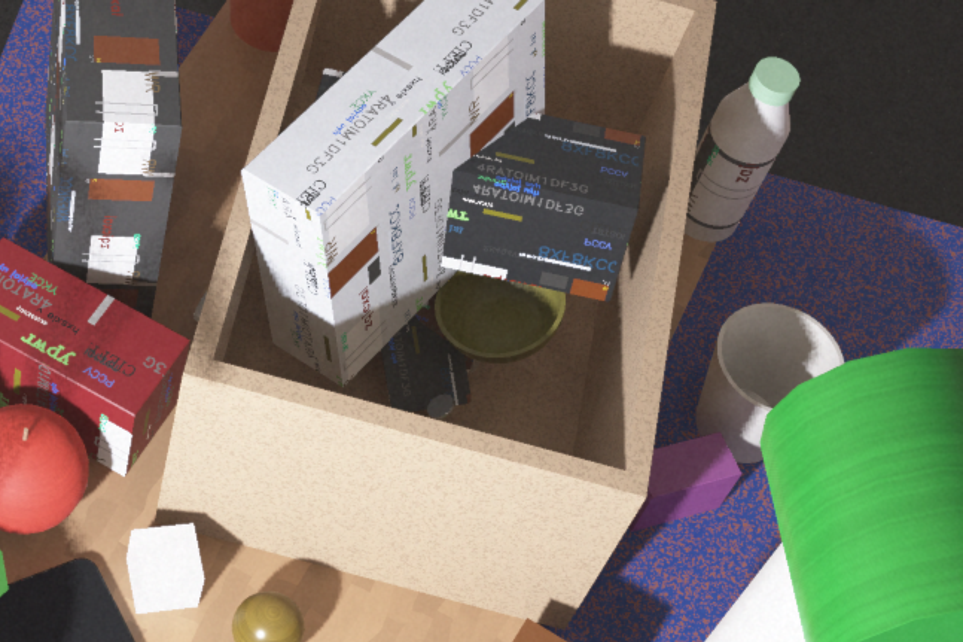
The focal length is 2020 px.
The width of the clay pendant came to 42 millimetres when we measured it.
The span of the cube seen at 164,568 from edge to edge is 41 millimetres.
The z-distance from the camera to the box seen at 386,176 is 1120 millimetres.
